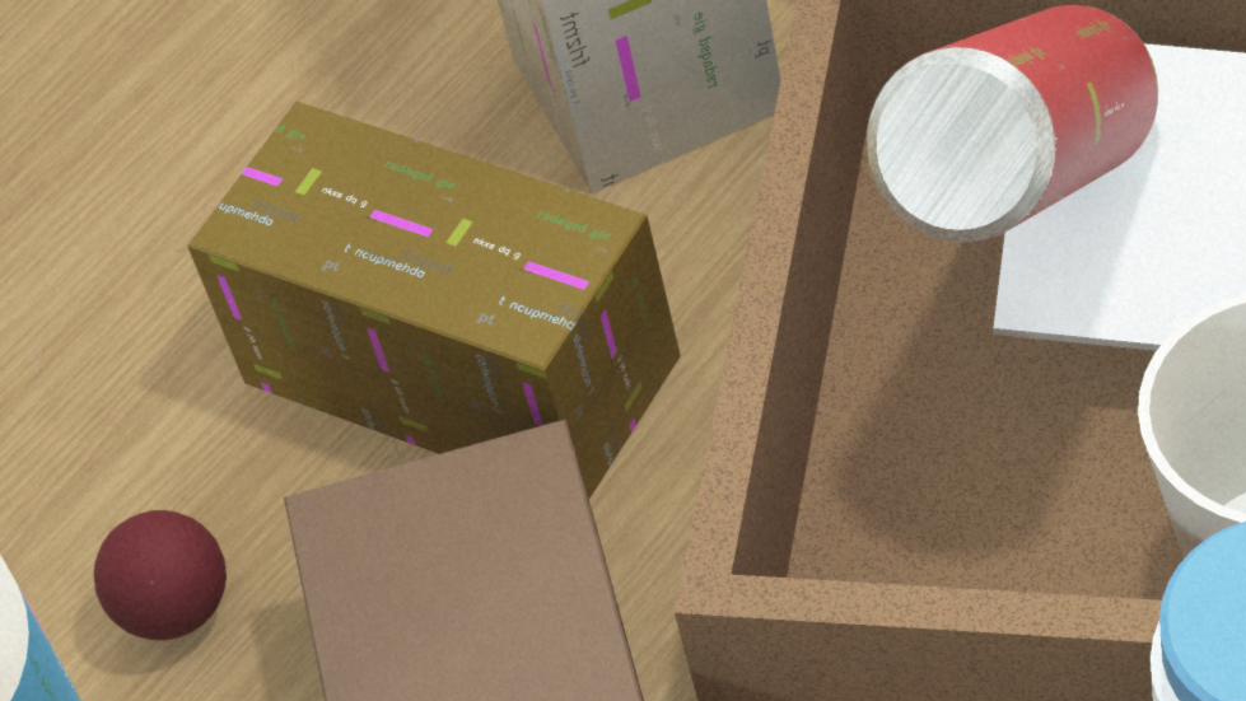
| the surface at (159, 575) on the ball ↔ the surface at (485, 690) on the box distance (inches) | 4.8 |
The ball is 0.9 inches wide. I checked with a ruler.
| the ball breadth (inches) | 0.9 |
